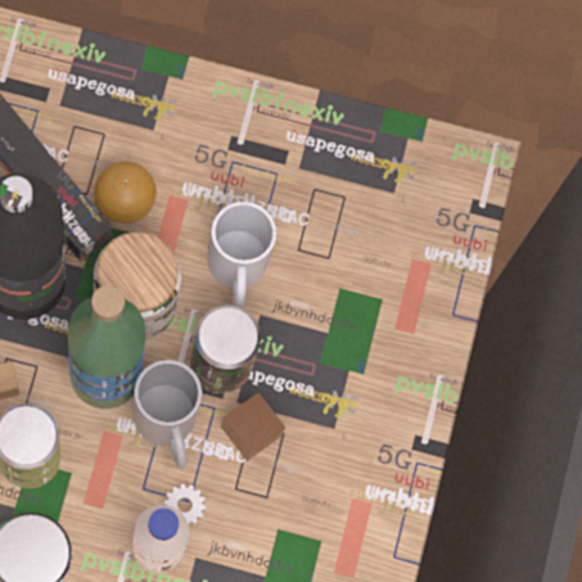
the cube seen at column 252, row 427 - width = 0.05 metres
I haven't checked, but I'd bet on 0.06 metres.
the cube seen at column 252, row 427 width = 0.05 metres
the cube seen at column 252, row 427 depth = 2.26 metres
